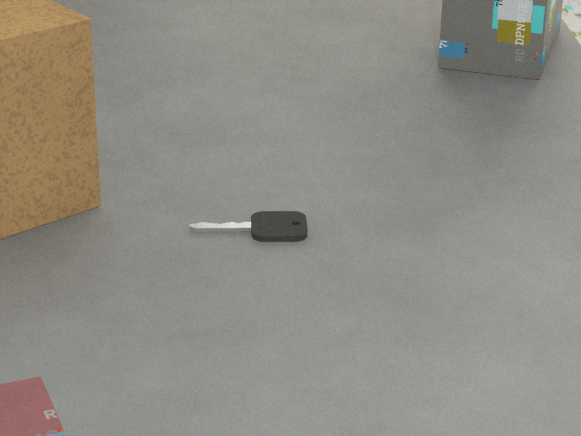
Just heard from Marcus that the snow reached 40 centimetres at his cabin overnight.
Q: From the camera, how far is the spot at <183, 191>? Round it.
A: 69 centimetres
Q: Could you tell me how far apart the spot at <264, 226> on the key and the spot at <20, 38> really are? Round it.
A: 14 centimetres
